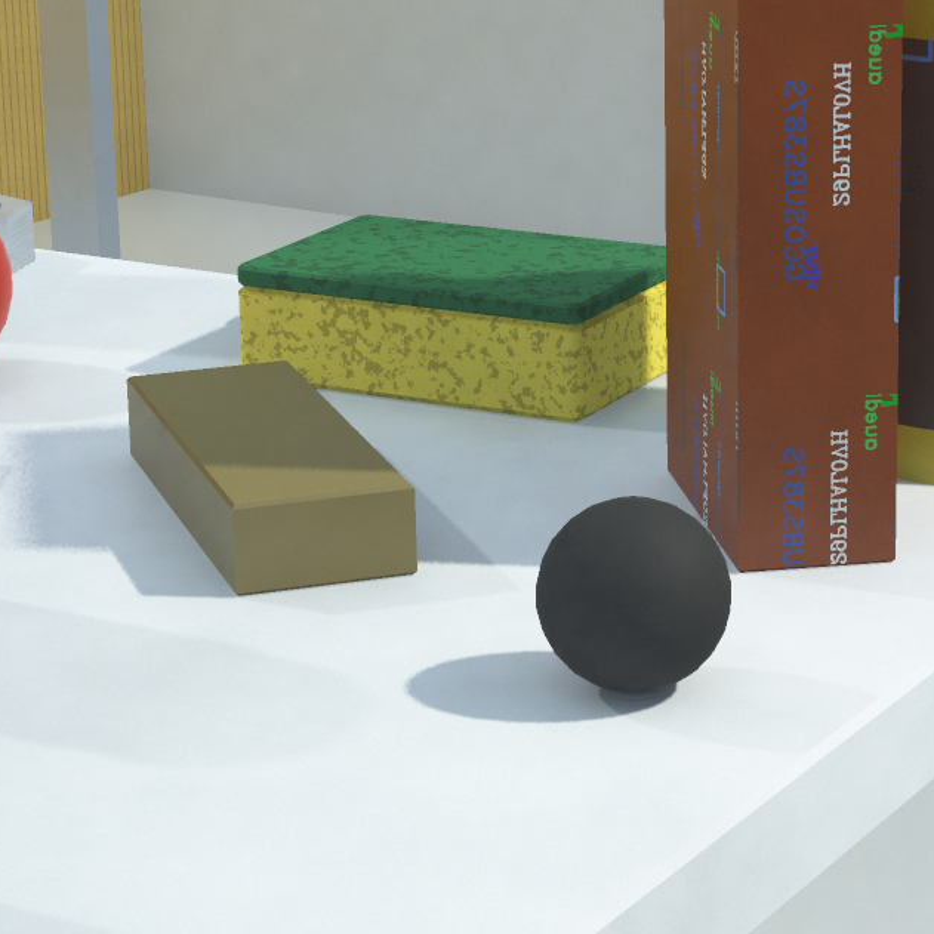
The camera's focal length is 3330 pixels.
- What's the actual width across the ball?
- roughly 42 mm
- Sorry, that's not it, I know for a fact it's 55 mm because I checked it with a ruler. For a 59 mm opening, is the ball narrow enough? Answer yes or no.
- yes
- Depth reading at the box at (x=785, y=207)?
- roughly 1027 mm
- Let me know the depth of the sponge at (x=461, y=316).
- roughly 1233 mm
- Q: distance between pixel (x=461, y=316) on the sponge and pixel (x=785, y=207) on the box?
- roughly 231 mm
